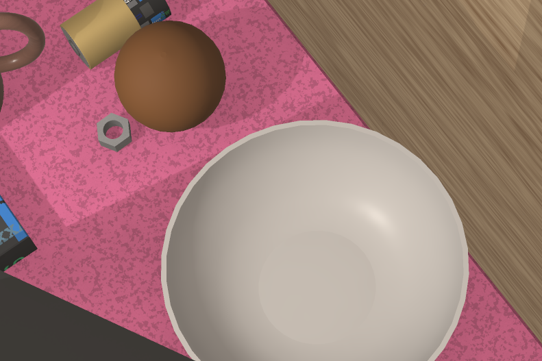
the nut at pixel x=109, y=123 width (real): 2 centimeters
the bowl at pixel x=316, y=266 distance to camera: 95.3 centimeters
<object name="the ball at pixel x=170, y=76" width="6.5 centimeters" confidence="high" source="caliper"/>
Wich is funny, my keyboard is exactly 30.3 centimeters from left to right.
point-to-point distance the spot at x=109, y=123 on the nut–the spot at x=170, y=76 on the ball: 7.3 centimeters
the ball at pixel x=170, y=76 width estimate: 6.5 centimeters
